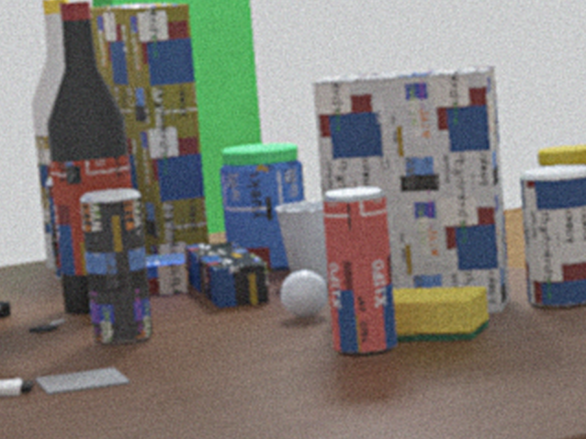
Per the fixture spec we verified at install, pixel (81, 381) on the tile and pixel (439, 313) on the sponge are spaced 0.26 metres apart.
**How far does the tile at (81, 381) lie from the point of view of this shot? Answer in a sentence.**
It's 1.51 metres away.

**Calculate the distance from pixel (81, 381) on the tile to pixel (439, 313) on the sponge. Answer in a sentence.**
That's given as 0.26 metres.

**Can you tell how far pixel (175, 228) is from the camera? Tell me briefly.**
Depth: 2.05 metres.

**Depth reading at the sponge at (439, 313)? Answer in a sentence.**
The depth is 1.55 metres.

